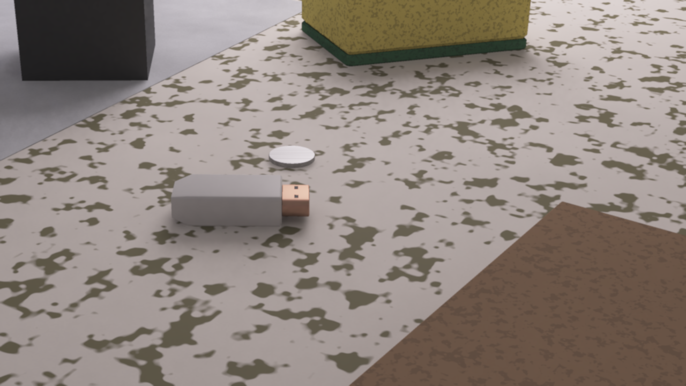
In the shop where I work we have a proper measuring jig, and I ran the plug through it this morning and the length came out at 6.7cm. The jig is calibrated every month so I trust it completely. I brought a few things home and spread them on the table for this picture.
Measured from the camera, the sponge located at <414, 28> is 75.3cm away.
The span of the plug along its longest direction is 6.7cm.
